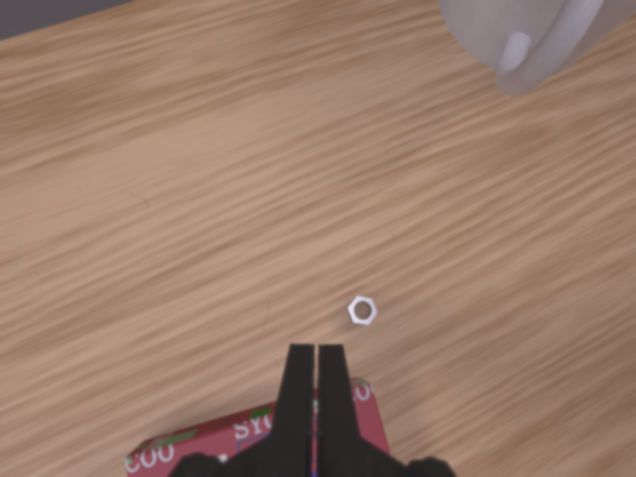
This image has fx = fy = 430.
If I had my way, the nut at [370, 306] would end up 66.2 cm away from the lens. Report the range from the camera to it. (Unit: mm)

160 millimeters.

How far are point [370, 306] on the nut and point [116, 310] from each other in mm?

91 millimeters.

